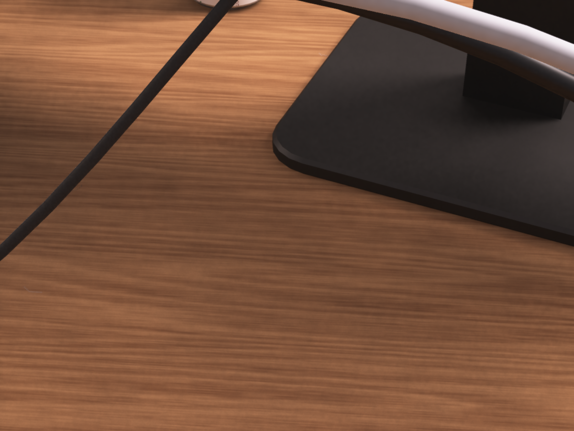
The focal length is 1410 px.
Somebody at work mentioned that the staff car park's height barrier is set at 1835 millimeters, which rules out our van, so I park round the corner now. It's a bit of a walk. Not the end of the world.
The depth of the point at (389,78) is 779 millimeters.
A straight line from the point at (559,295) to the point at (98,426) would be 223 millimeters long.
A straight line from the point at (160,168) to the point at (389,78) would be 143 millimeters long.
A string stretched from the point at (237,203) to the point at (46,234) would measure 96 millimeters.
